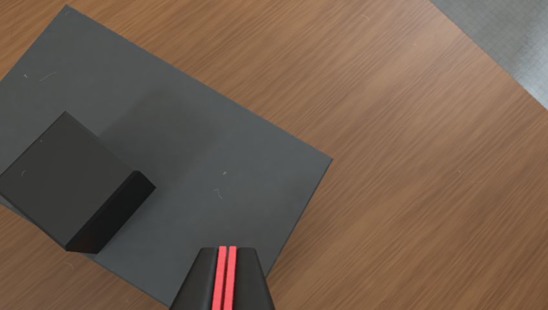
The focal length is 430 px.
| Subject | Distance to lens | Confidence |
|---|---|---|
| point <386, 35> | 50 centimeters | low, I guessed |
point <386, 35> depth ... 29 centimeters
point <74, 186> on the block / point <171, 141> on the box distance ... 4.8 centimeters
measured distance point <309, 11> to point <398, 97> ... 8.3 centimeters
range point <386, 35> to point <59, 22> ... 19.9 centimeters
